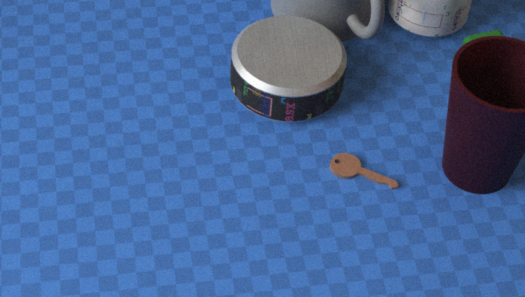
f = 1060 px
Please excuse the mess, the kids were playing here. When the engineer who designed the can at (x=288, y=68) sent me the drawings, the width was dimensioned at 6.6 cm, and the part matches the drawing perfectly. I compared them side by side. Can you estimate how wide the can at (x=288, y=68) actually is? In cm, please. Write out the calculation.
Physical size ≈ 6.6 cm (your figure)
So the width is 6.6 cm.
